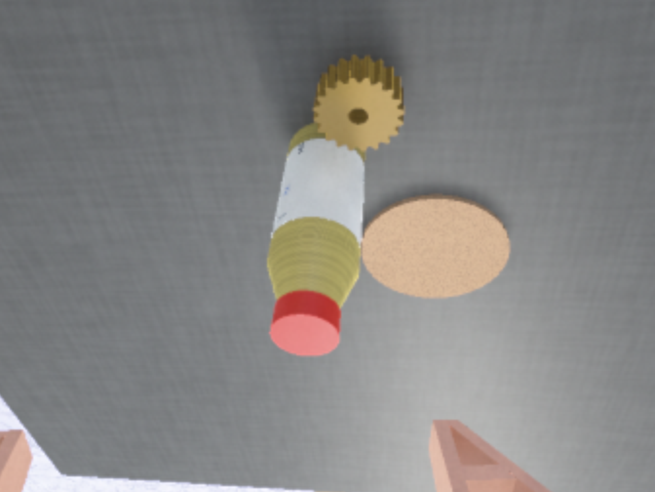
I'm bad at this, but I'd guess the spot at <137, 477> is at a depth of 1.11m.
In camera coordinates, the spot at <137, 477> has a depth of 0.73m.
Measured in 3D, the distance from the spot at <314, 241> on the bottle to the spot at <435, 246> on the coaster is 0.14m.
